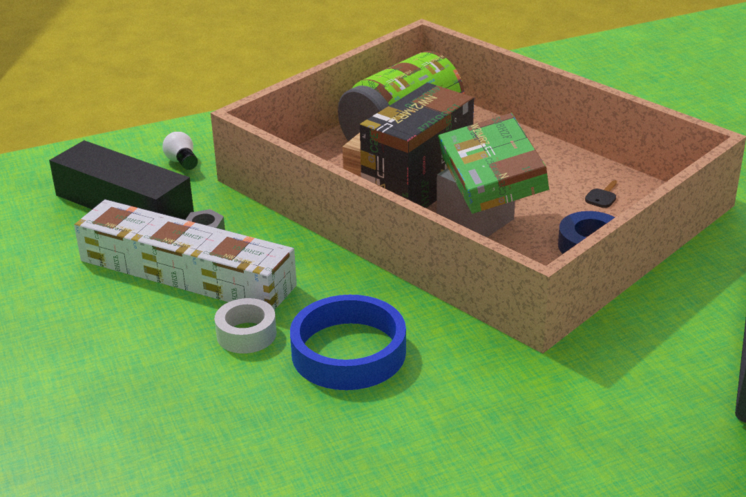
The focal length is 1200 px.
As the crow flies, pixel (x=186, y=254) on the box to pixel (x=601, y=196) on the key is 399 millimetres.
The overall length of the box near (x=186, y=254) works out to 202 millimetres.
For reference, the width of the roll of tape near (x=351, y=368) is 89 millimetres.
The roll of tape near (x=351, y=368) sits 906 millimetres from the camera.
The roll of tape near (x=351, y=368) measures 89 millimetres across.
